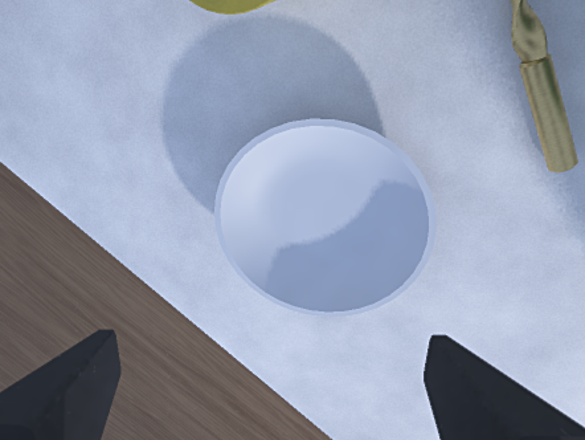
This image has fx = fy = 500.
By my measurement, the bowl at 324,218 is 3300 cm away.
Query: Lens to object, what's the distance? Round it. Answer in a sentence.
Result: 3300 cm can't be right. It looks like about 25 cm.
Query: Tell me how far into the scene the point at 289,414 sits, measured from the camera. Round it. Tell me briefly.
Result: 165 cm.
